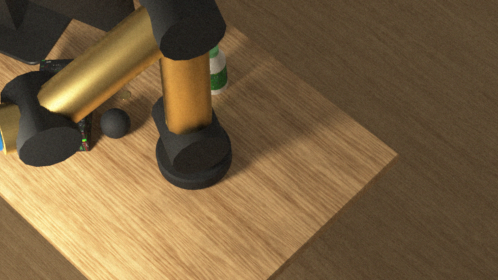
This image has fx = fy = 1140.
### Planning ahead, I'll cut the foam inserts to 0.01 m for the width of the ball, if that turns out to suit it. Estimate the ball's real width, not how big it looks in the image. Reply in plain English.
The true width of the ball is 0.05 m.

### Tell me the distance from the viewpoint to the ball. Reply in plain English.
The ball sits 2.08 m from the camera.

